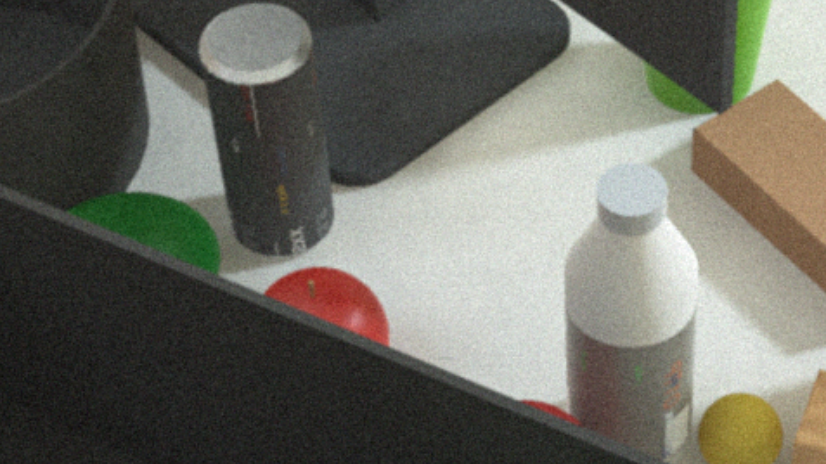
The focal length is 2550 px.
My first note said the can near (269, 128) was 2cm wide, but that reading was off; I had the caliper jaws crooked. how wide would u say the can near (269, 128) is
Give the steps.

Depth ≈ 122.4 cm
Endpoints: (215, 140), (320, 121)
Span in the image = sqrt((320 - 215)^2 + (140 - 121)^2) = 107 px
Actual span = depth * span in the image / focal length = 122.4 * 107 / 2550 = 5.1 cm
